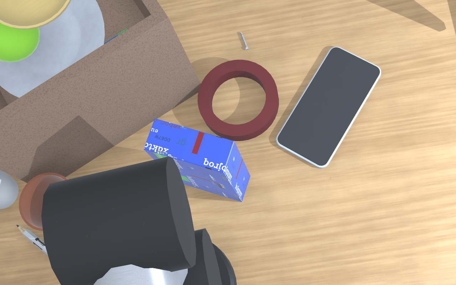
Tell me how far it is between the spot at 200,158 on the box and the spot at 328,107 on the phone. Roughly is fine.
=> Around 24 centimeters
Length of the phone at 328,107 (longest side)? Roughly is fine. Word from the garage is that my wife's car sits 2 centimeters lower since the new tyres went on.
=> Around 16 centimeters
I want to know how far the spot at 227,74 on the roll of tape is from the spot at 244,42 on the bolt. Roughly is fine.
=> Around 6 centimeters
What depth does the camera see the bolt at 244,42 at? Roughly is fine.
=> Around 90 centimeters
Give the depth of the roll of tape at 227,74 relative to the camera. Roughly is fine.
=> Around 87 centimeters
